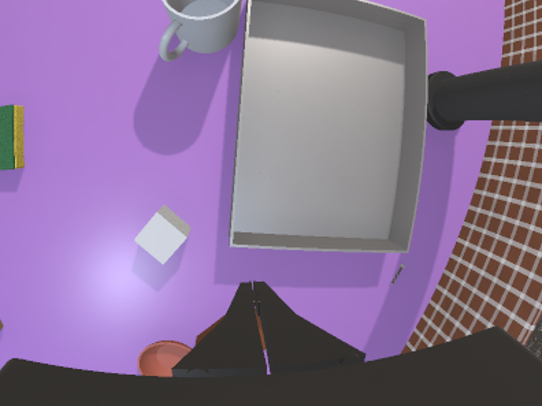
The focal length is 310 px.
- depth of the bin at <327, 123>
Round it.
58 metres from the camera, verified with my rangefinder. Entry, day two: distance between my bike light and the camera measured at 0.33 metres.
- About 0.4 metres, going by the photo. Is 58 metres a typo?
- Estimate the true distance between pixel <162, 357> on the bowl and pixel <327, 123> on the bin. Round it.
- About 0.42 metres.
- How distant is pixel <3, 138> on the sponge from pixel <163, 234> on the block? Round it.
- About 0.27 metres.
